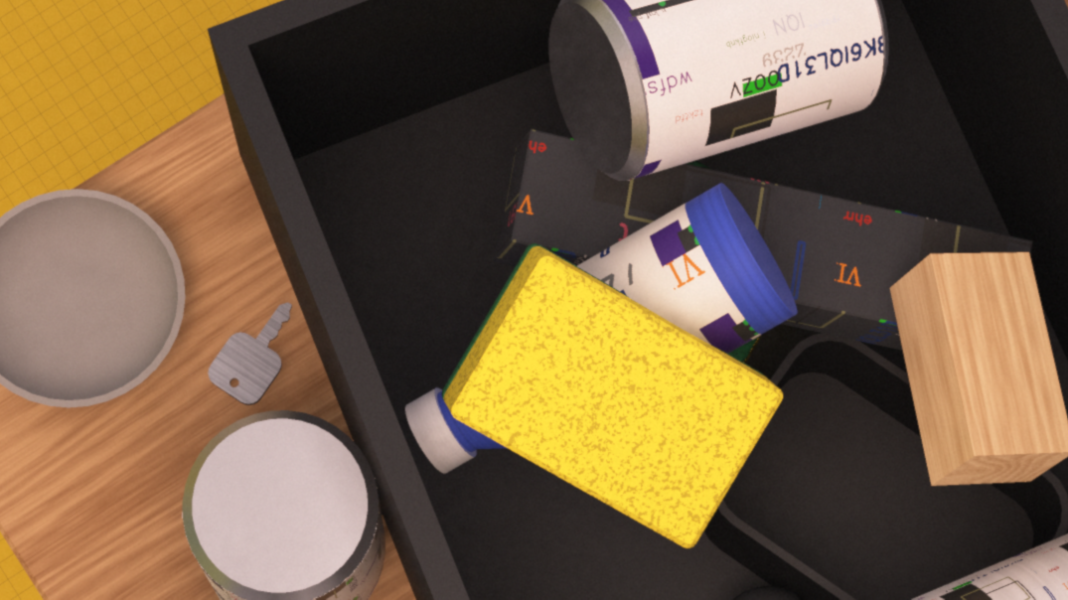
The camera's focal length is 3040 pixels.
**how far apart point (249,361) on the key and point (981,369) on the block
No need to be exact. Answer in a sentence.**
I'd say 31 centimetres.

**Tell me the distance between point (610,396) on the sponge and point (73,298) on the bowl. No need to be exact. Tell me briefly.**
Around 28 centimetres, point to point.

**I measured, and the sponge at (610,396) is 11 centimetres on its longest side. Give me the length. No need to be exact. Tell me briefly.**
According to the information above, 11 centimetres.

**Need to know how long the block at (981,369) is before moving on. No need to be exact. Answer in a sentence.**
It's 9 centimetres long.

